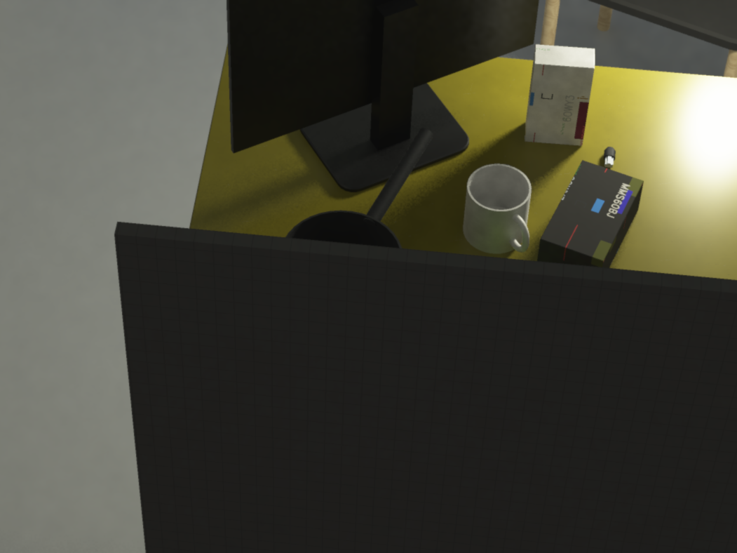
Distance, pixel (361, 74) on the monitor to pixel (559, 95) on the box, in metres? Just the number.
0.3

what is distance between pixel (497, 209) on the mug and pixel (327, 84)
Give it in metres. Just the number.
0.31

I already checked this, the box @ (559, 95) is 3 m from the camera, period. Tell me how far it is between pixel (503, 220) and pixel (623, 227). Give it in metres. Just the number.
0.17

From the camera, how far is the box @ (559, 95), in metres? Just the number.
3

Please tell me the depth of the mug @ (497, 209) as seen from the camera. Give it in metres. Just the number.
2.99

